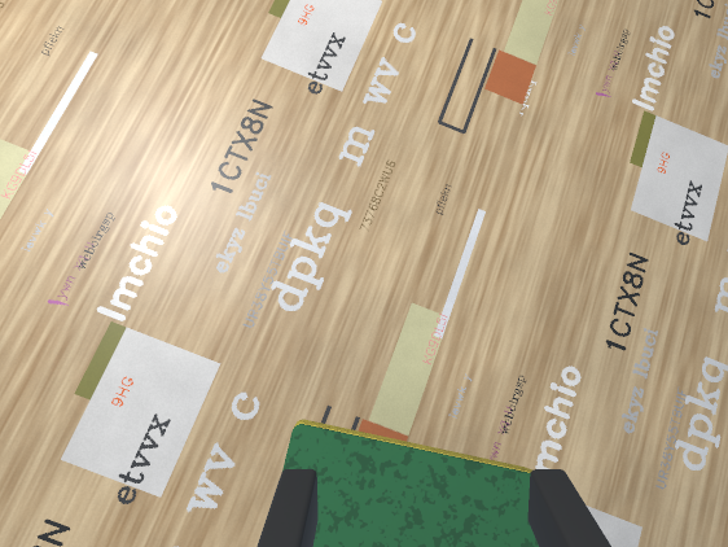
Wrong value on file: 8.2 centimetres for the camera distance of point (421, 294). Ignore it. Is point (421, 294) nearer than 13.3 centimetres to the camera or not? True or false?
false
